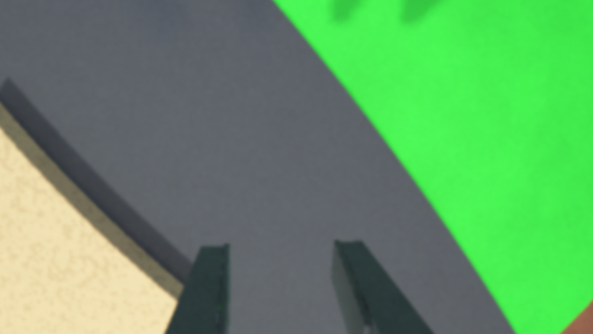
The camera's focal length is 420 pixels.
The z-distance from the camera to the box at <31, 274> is 20.4 centimetres.
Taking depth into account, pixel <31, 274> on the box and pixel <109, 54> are 13.7 centimetres apart.
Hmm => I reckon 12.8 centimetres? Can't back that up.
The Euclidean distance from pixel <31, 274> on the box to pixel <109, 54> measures 13.7 centimetres.
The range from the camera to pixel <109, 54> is 19.9 centimetres.
